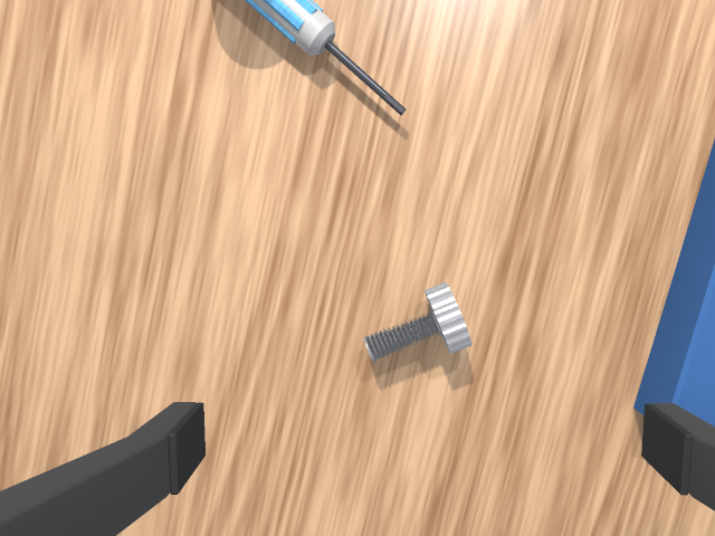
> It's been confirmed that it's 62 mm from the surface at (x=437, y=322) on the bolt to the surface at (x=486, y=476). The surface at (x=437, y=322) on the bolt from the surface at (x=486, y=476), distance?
62 mm.
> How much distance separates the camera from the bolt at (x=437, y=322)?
Roughly 163 mm.
